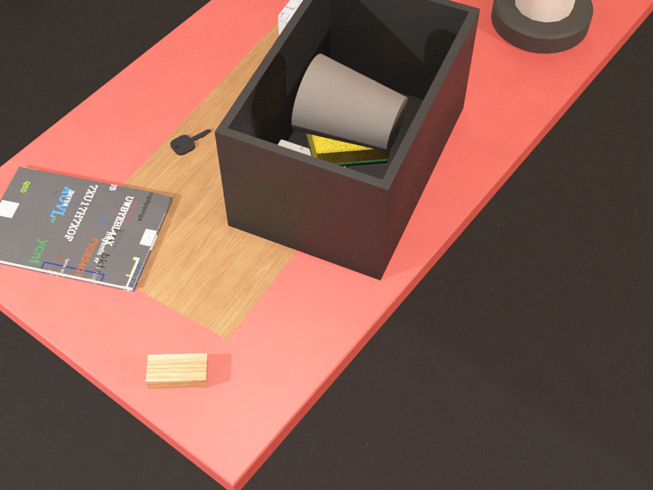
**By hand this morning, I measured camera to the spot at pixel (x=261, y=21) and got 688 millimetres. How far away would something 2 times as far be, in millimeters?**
1376 millimetres

